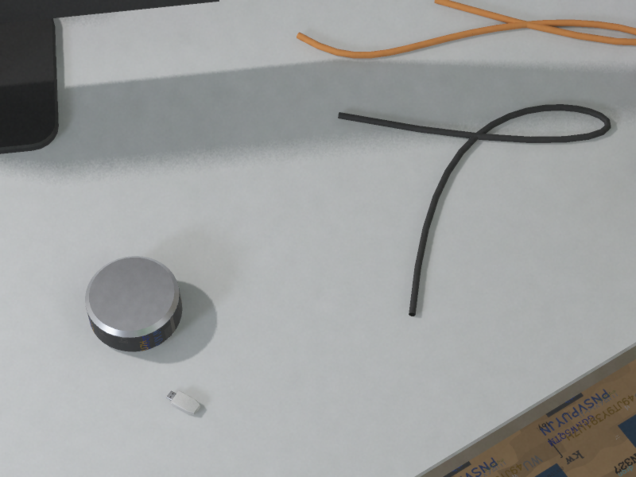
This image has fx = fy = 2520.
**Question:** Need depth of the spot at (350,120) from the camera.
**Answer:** about 2.39 m

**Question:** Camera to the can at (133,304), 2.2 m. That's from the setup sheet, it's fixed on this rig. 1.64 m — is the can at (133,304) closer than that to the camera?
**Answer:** no

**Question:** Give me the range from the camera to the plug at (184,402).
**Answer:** about 2.18 m

